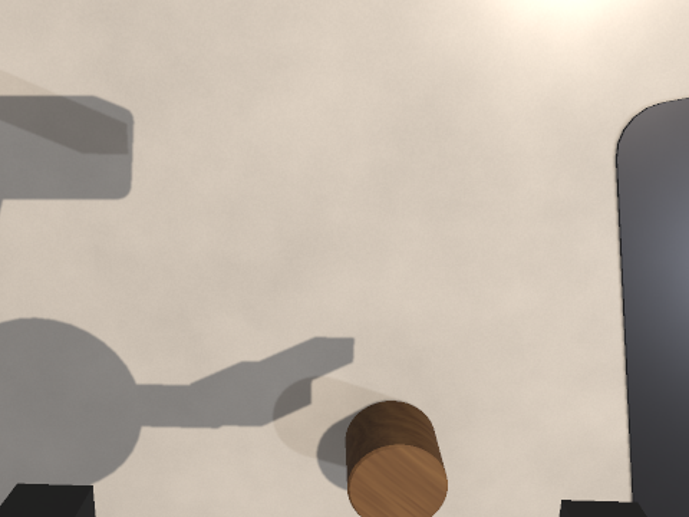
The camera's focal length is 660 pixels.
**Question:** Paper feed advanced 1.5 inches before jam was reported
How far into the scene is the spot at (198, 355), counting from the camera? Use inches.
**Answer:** 9.8 inches

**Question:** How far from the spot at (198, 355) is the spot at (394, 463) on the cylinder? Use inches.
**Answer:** 3.3 inches

